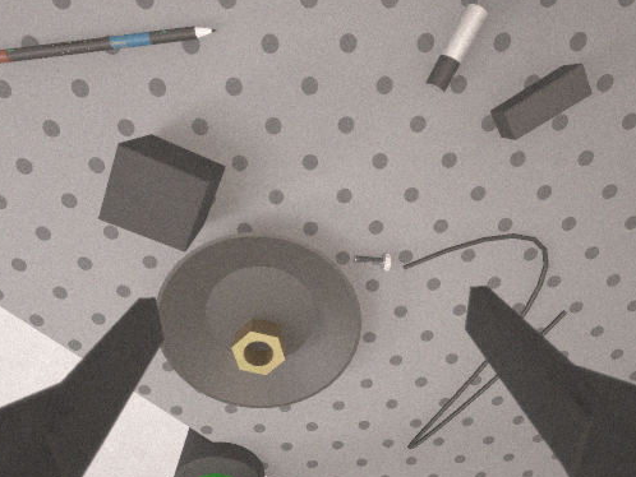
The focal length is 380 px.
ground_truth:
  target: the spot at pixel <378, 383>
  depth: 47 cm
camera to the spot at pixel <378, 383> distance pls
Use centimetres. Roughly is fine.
47 cm
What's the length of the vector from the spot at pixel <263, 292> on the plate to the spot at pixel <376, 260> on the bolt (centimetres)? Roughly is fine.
12 cm
